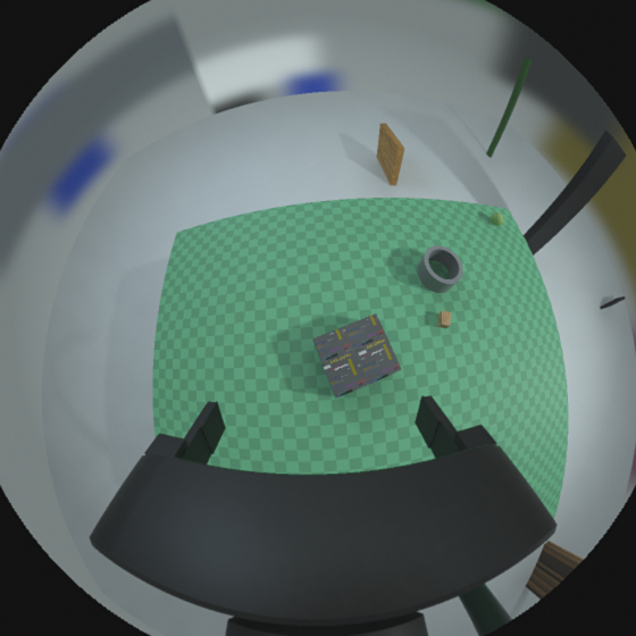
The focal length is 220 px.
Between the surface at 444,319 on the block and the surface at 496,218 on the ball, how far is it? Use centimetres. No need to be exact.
about 41 cm
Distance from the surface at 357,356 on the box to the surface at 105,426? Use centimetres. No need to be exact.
about 223 cm
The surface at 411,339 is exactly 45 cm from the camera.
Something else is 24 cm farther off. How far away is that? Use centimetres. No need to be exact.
69 cm
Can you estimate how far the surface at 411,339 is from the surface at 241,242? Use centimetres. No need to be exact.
about 50 cm
